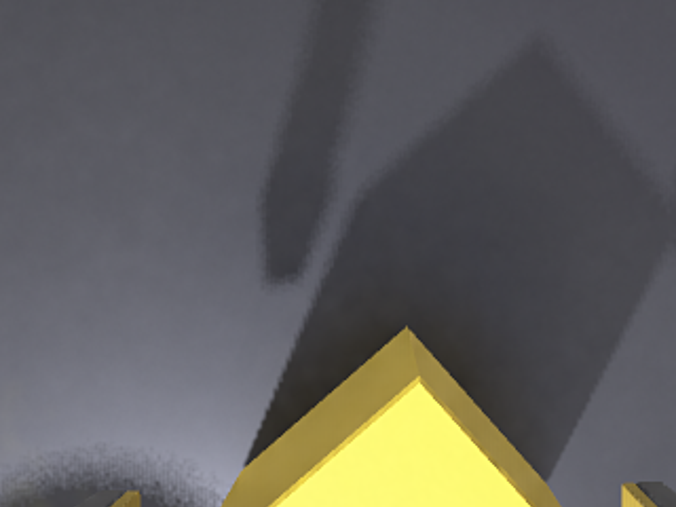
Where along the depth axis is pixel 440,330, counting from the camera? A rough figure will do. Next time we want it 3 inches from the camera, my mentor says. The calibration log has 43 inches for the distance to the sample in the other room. 6 inches
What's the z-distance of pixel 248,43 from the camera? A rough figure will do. 6 inches
